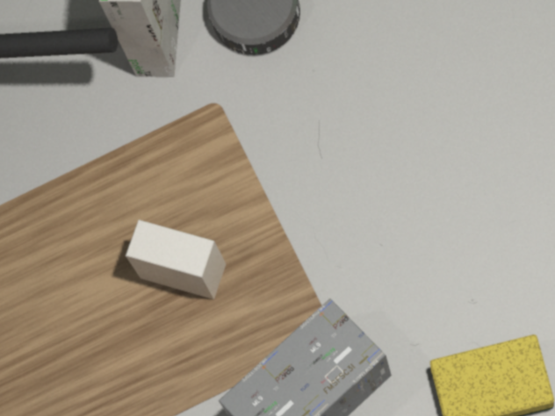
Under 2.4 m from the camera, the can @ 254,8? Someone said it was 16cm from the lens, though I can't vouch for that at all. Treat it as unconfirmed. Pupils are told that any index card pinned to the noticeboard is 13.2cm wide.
yes
